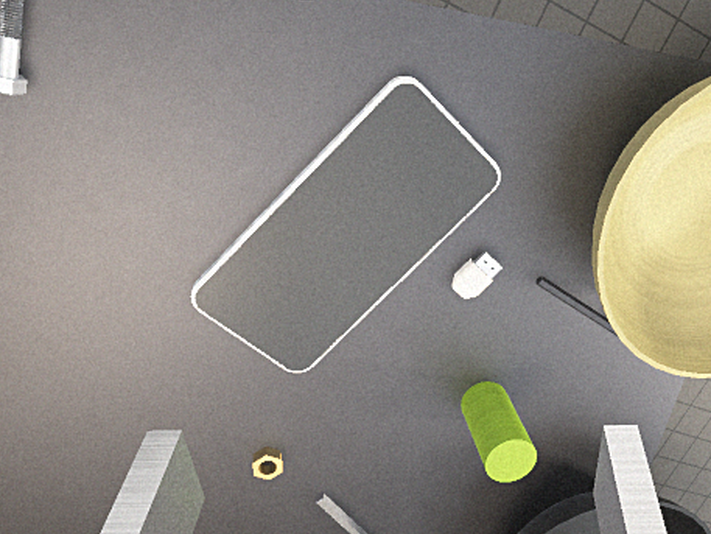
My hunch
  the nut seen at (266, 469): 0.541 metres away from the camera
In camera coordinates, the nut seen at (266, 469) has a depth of 0.435 metres.
